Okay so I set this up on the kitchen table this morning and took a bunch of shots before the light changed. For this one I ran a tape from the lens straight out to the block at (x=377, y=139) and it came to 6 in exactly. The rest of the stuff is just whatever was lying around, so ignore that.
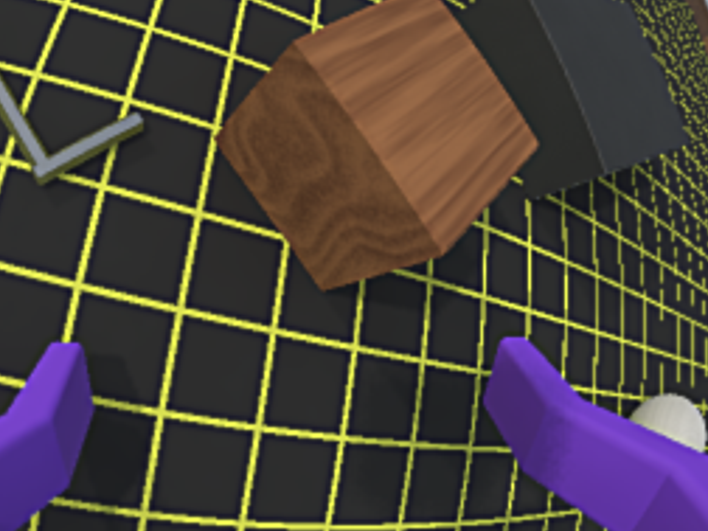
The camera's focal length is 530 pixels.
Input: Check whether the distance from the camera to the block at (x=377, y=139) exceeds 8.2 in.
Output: No
